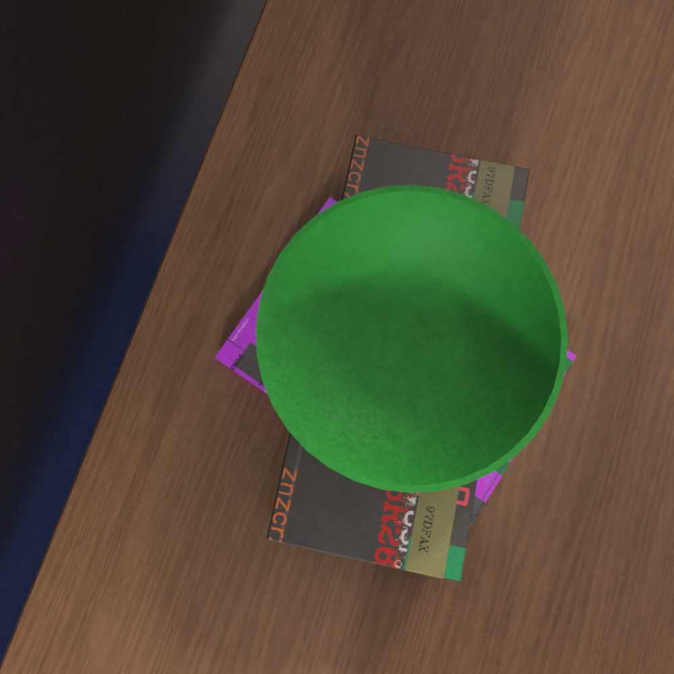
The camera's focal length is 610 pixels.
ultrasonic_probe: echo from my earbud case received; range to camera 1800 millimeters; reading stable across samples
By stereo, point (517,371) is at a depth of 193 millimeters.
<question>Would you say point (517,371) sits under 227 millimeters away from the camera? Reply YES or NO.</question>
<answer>YES.</answer>
